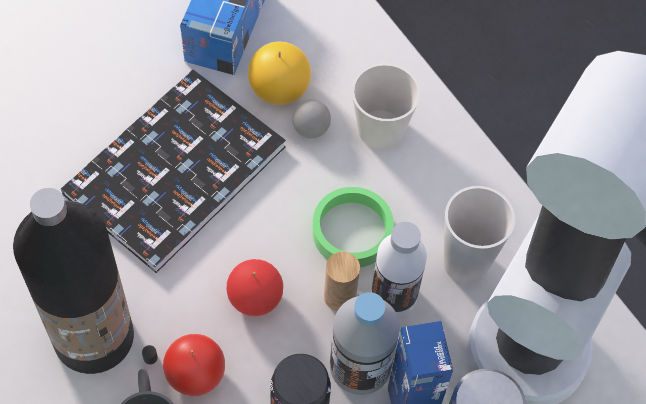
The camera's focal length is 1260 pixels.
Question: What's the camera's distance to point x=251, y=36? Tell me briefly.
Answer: The camera sees point x=251, y=36 at a depth of 1.57 meters.

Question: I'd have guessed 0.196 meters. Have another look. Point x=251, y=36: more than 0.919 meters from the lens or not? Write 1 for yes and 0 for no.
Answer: 1

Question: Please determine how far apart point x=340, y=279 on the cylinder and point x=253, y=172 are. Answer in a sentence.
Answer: As the crow flies, point x=340, y=279 on the cylinder to point x=253, y=172 is 0.203 meters.

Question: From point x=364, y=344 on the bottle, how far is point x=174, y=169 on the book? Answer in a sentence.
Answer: Going straight from point x=364, y=344 on the bottle to point x=174, y=169 on the book covers 0.348 meters.

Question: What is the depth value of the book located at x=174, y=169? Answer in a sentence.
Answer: Measured from the camera, the book located at x=174, y=169 is 1.46 meters away.

